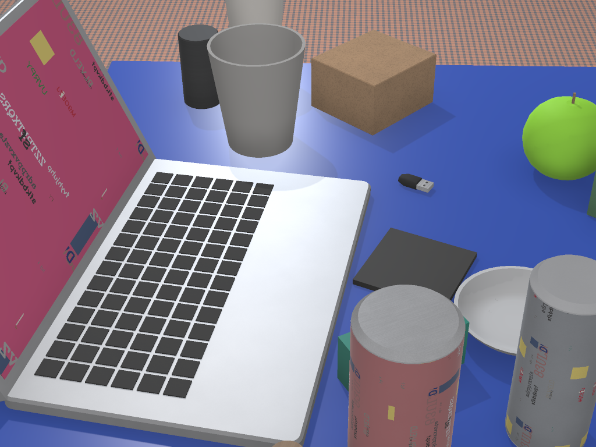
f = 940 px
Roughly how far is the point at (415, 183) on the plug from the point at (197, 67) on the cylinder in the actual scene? 10.3 inches
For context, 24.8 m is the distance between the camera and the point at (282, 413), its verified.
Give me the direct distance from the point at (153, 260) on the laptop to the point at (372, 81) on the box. 11.6 inches
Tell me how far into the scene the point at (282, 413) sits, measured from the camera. 24.8 m can't be right. It looks like about 24.8 inches.
